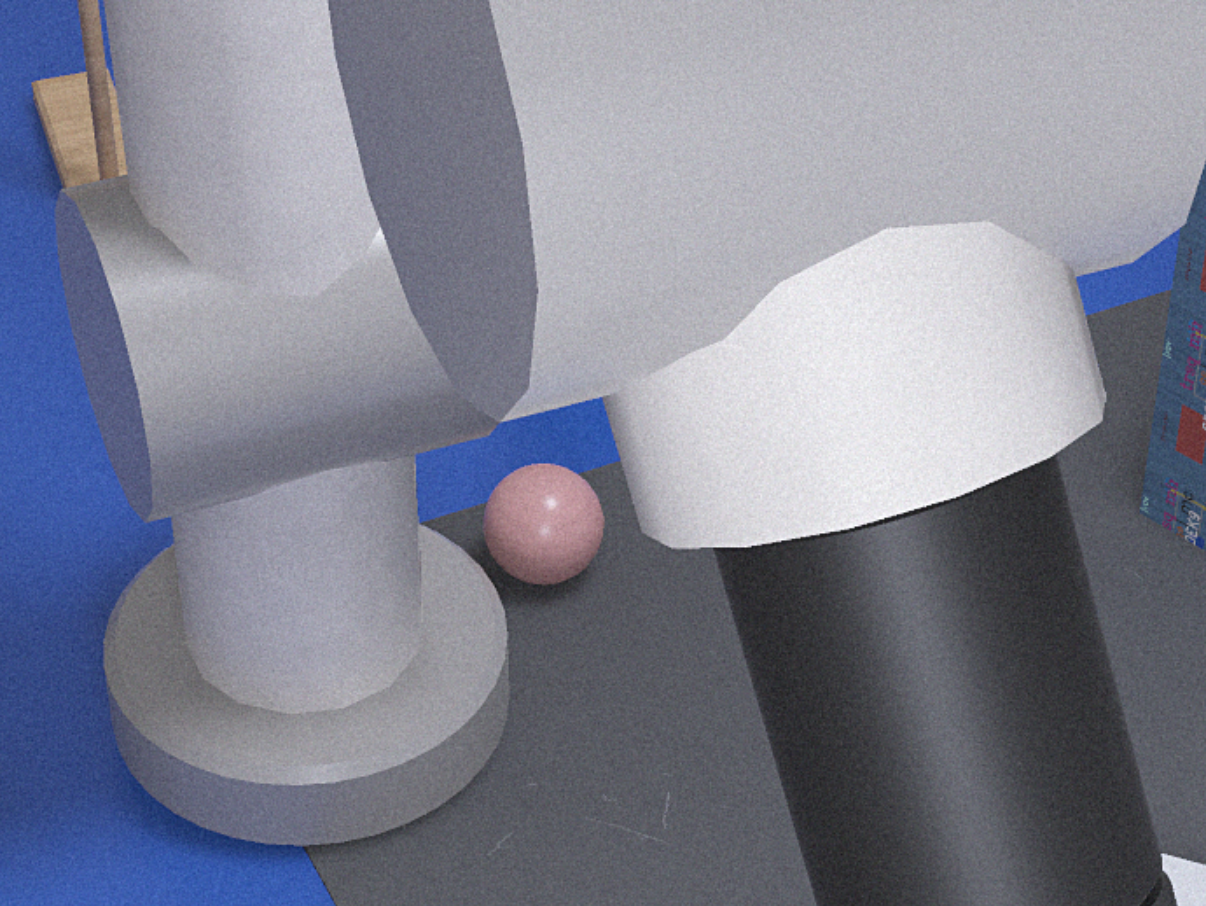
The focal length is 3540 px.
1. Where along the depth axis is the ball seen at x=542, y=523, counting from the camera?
114.8 cm.
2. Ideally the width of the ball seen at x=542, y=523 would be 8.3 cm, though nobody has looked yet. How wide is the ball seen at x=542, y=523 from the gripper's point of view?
3.8 cm.
